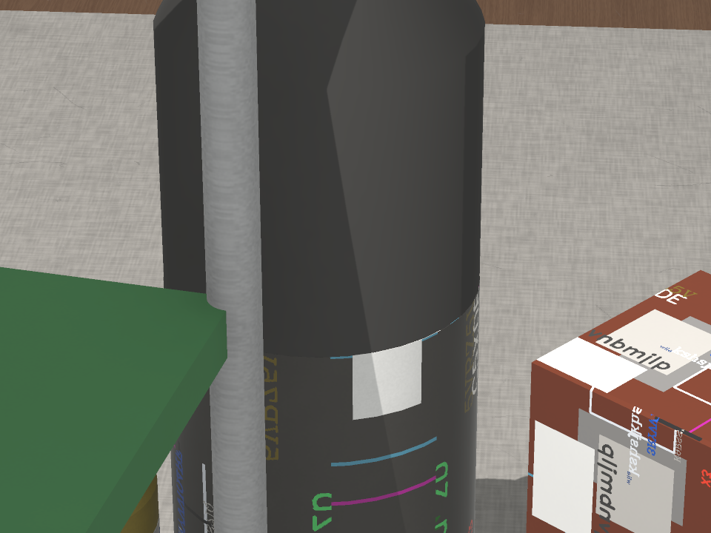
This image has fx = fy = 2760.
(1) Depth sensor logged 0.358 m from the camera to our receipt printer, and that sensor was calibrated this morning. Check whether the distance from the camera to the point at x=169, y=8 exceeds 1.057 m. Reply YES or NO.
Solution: NO
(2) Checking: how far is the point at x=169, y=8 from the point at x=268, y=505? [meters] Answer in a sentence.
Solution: I get 0.14 m.
